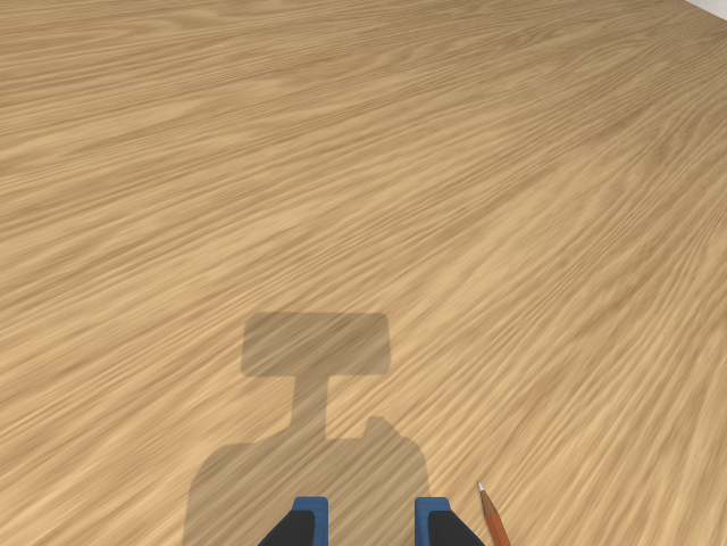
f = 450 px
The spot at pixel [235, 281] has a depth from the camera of 0.262 metres.
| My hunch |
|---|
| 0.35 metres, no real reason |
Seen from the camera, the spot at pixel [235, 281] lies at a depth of 0.262 metres.
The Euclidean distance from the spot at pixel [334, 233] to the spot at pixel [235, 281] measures 0.074 metres.
